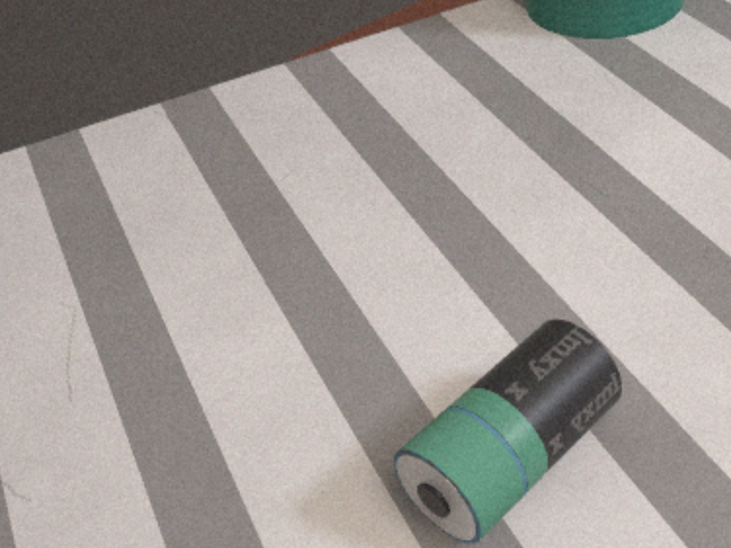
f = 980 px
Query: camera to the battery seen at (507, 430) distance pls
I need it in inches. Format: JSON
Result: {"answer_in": 8}
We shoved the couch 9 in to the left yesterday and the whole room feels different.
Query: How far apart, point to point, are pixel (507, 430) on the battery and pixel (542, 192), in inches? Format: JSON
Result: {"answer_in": 4.8}
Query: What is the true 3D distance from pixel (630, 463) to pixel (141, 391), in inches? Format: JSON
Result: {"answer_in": 5.1}
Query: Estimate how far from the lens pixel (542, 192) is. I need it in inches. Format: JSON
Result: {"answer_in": 12.1}
